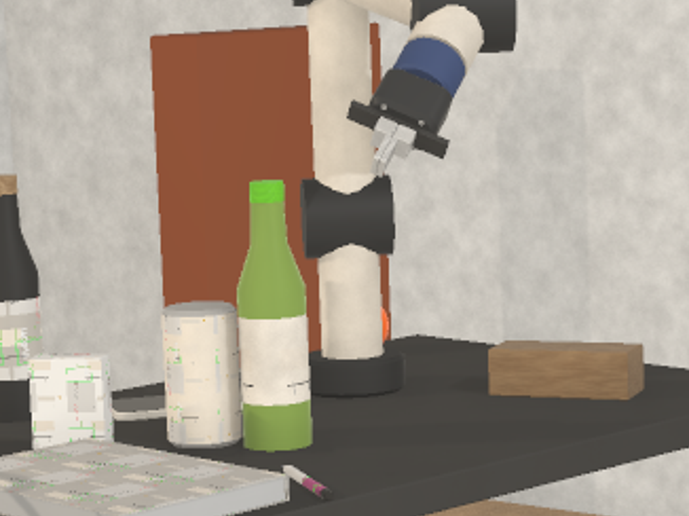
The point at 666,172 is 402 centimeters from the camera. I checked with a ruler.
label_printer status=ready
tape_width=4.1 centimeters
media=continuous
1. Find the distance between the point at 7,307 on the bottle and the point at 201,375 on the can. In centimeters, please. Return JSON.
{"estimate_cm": 22}
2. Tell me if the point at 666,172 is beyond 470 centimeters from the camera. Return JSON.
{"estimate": false}
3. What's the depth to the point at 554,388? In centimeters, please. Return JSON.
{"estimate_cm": 192}
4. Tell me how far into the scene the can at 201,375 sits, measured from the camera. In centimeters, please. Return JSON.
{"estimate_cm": 177}
